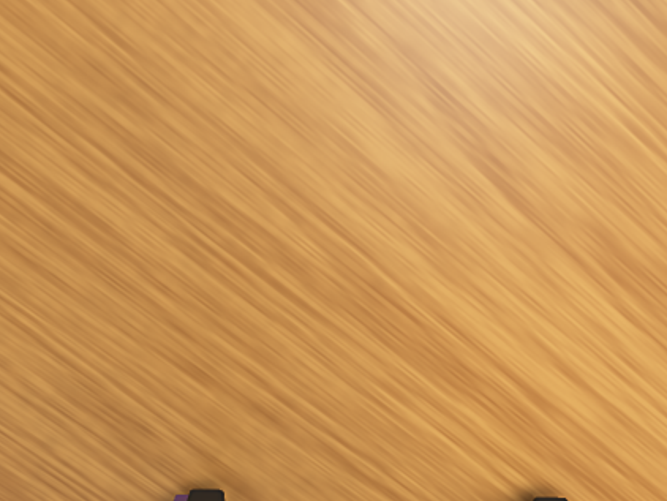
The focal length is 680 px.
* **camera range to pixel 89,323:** 10.6 centimetres
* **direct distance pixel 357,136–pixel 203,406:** 5.1 centimetres
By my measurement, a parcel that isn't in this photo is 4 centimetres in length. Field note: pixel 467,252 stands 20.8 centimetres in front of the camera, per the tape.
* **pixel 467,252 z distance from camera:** 20.8 centimetres
